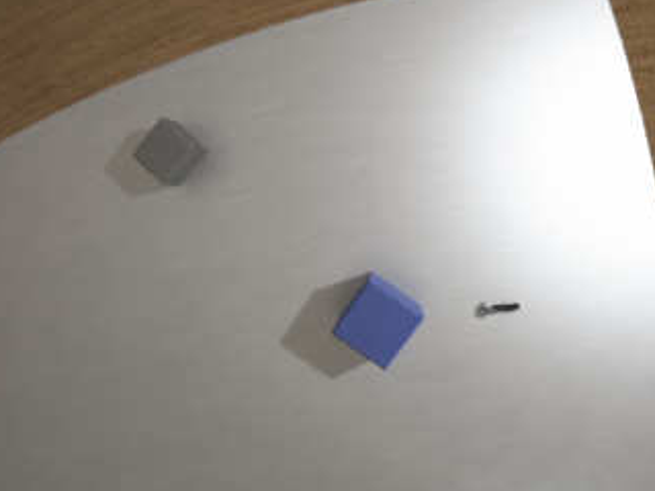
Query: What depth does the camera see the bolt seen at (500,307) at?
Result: around 35.7 centimetres
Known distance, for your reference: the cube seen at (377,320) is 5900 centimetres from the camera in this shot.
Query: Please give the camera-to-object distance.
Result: I think there's been a mix-up: it looks like 33.3 centimetres, not 5900 centimetres.
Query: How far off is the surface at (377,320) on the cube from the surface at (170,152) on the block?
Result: around 17.4 centimetres
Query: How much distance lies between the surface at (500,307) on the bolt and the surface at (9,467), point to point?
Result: around 46.1 centimetres
